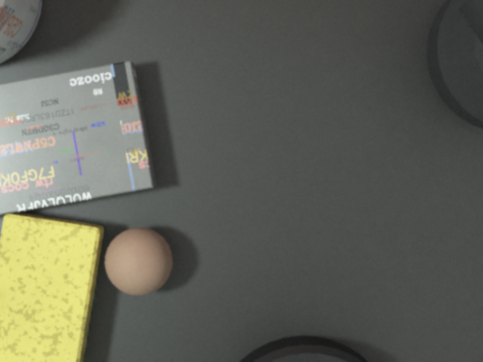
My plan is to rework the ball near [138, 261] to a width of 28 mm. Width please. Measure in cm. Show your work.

Depth ≈ 52.5 cm
Edge pixels: (105, 261), (171, 261)
Span in the image = 171 − 105 = 66 px
Focal length ≈ 900 px
Real span = depth × span in the image / focal length = 52.5 × 66 / 900 = 3.9 cm
